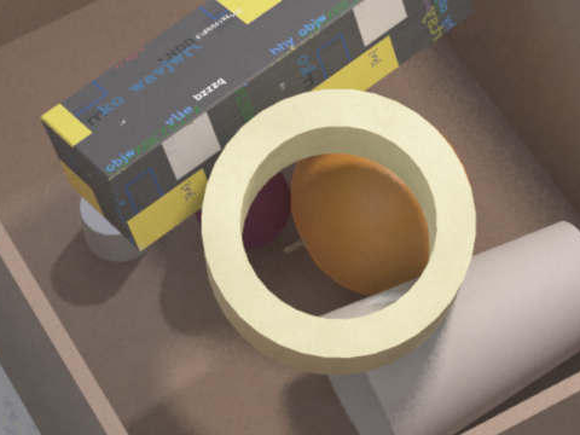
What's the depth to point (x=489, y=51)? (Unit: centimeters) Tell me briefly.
Point (x=489, y=51) has a depth from the camera of 119.3 centimetres.
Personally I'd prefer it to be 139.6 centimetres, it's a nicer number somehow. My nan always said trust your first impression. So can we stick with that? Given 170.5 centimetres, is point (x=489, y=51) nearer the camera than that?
yes
